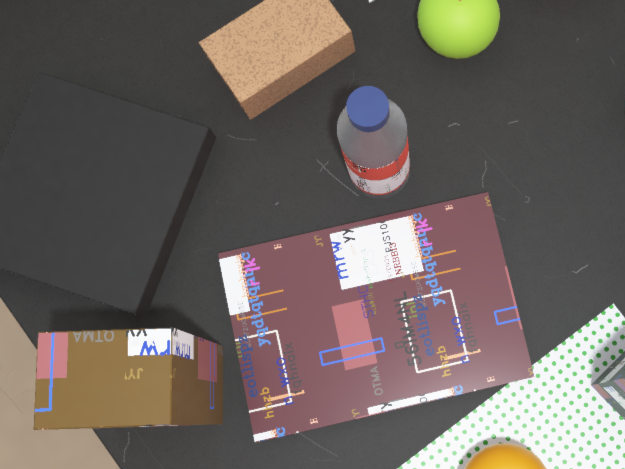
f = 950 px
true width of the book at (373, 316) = 6.3 in
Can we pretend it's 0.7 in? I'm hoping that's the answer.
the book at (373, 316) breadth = 6.3 in
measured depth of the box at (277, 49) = 31.5 in
